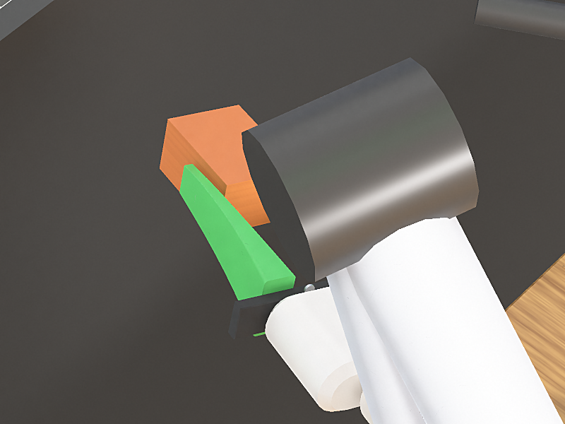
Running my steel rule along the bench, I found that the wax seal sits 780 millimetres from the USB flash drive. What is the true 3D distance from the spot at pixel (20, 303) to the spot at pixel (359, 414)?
I'd say 560 millimetres.
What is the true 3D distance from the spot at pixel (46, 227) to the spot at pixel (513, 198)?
Around 619 millimetres.
